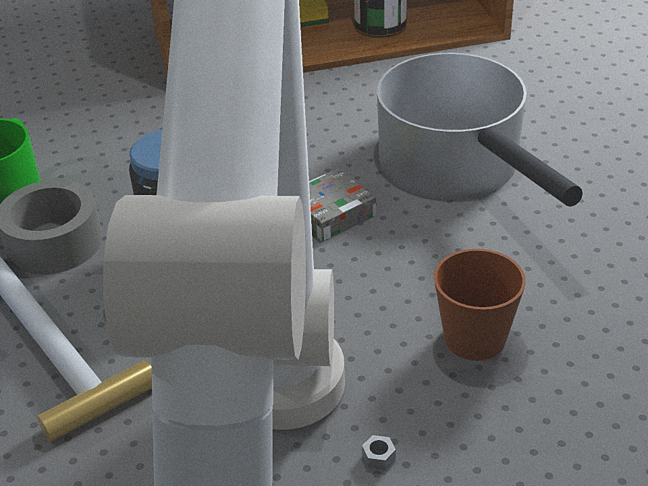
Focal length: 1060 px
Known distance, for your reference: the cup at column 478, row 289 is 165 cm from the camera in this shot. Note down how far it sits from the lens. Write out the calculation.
Distance ~ 165.0 cm (from the question)
No estimate is needed, so the answer is 165.0 cm.
